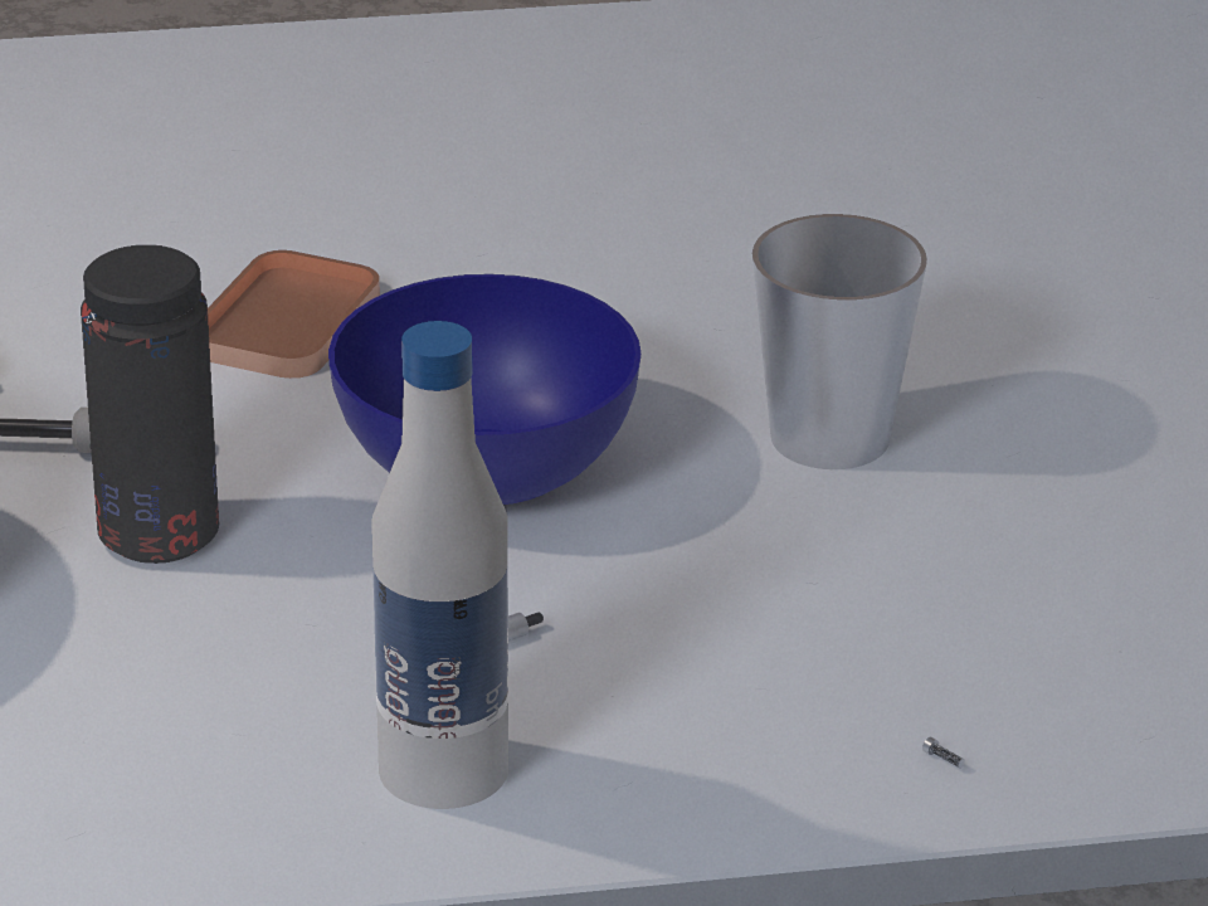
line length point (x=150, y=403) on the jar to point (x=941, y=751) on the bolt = 42 cm
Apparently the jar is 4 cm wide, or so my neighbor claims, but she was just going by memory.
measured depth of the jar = 177 cm
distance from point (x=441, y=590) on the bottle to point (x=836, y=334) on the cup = 34 cm
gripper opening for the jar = 6 cm
